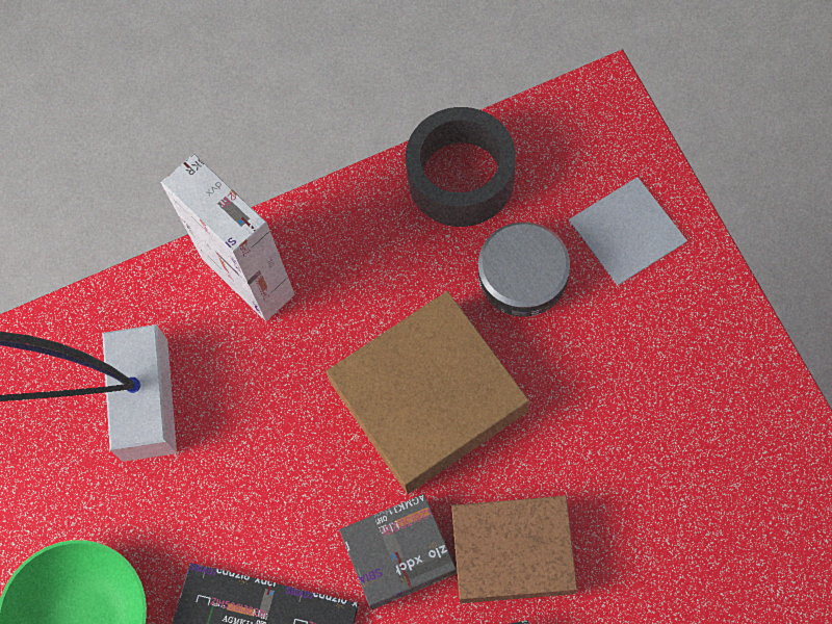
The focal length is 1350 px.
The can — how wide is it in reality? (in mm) 83 mm
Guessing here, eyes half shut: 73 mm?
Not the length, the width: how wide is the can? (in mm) 83 mm
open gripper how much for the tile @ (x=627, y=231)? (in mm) 80 mm
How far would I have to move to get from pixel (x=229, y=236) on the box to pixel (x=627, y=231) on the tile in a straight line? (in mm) 395 mm
